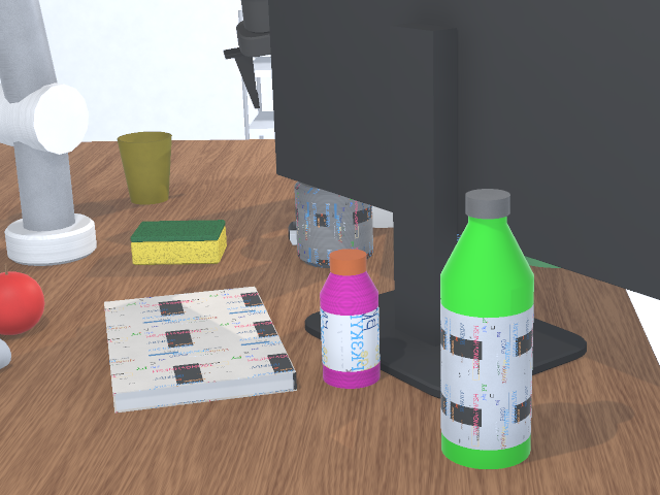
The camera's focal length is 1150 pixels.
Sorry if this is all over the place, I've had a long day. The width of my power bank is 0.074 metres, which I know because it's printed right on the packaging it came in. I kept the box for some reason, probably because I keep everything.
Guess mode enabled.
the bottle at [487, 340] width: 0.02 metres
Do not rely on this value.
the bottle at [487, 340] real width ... 0.063 metres
